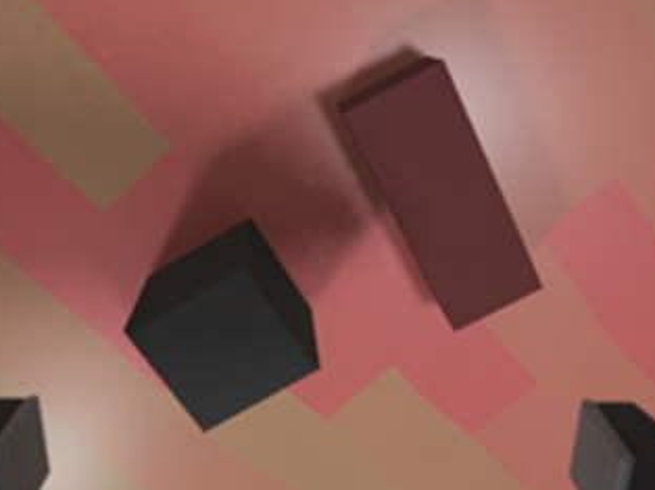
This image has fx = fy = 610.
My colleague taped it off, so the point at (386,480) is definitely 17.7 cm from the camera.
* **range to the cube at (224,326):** 12.2 cm
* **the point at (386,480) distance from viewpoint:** 17.7 cm
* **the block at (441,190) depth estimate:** 13.2 cm
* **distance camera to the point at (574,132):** 14.5 cm
